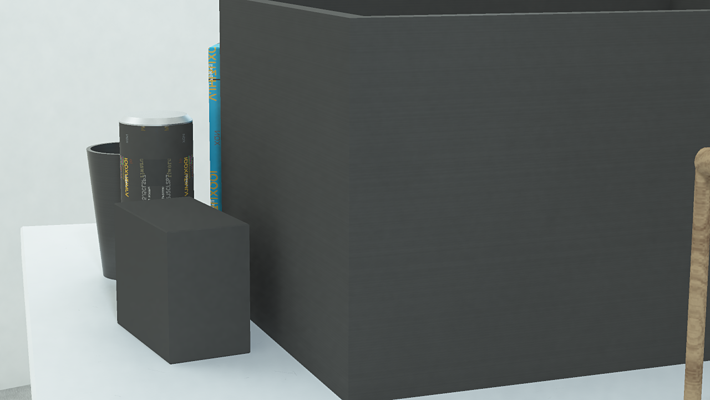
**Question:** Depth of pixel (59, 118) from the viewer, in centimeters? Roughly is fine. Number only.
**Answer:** 337

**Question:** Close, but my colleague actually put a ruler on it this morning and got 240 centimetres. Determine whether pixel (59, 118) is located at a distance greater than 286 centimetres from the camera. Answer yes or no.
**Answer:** No

